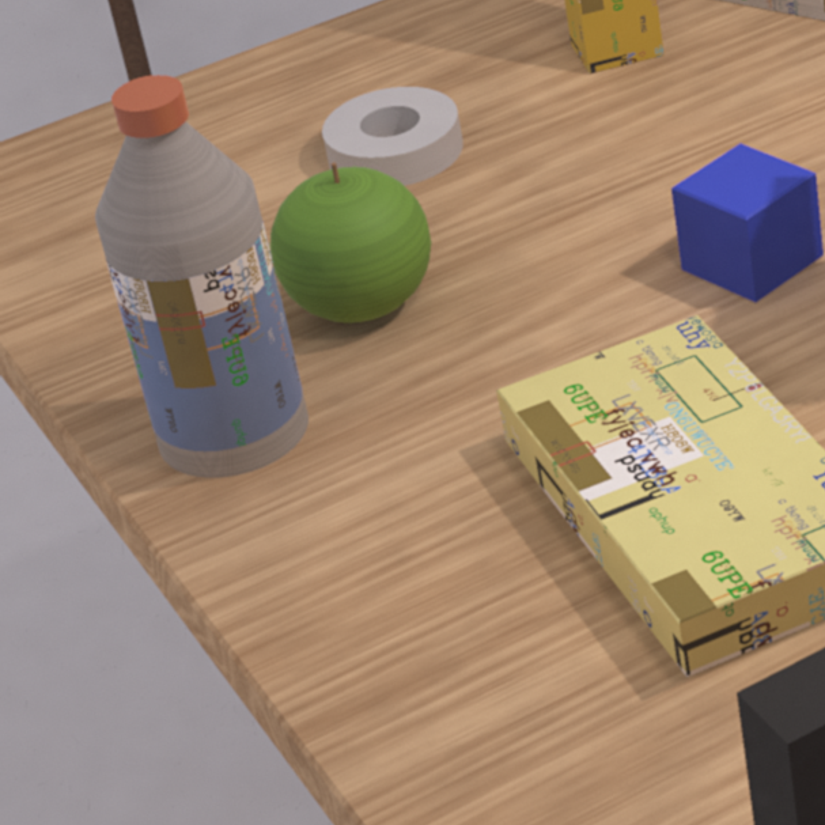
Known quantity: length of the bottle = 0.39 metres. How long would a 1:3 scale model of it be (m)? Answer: 0.13
